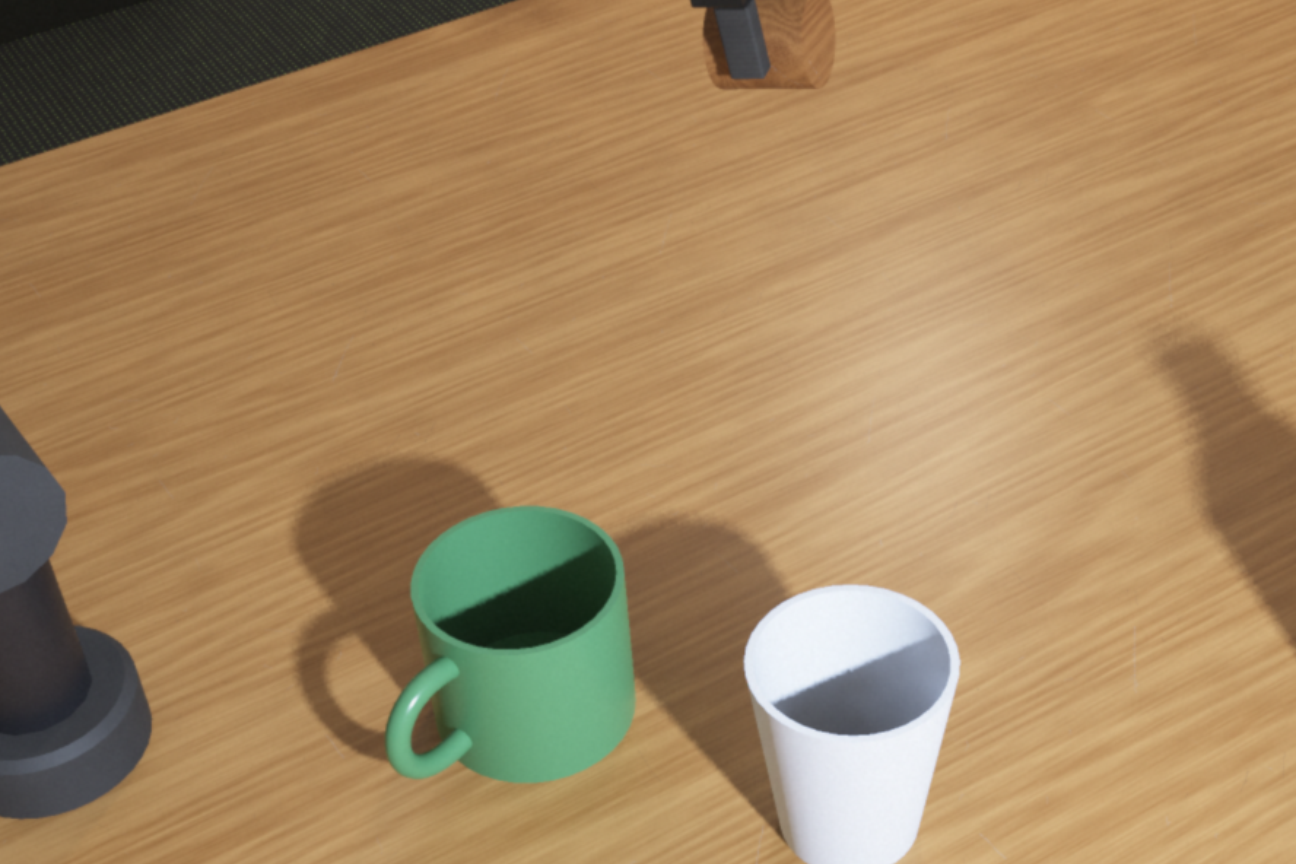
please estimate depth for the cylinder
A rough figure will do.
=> 83 cm
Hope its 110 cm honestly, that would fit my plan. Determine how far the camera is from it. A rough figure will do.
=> 83 cm
